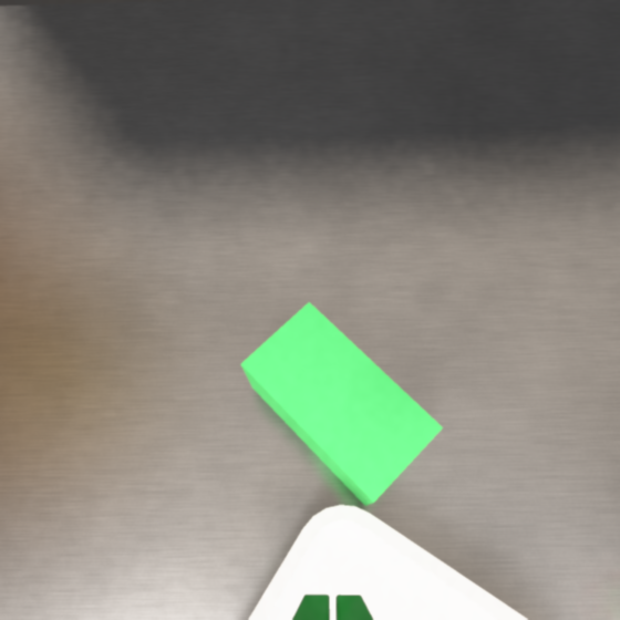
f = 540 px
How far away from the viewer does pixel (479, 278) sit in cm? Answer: Pixel (479, 278) sits about 26.8 centimeters away.
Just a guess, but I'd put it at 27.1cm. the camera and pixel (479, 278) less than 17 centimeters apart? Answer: No
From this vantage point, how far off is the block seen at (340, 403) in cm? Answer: 20.7 centimeters from the camera.
